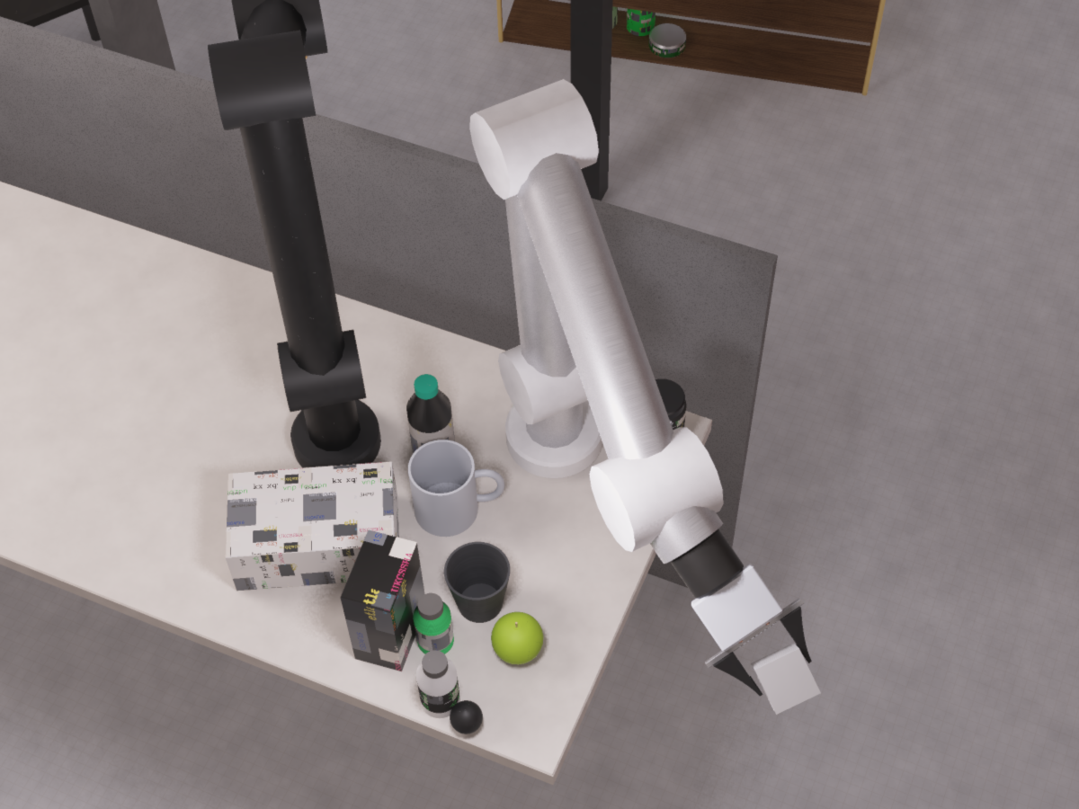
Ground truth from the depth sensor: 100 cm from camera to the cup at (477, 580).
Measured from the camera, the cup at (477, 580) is 100 cm away.
